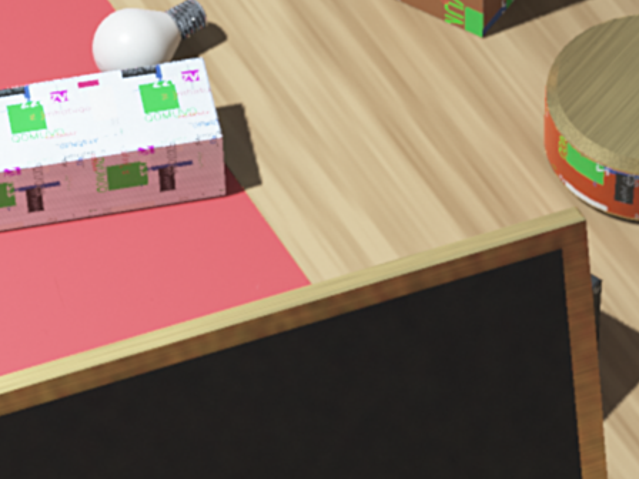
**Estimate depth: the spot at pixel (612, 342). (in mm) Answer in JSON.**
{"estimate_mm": 1379}

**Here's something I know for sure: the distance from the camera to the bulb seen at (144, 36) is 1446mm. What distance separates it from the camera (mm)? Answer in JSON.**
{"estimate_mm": 1446}

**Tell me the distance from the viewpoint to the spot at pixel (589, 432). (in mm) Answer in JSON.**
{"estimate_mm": 1195}

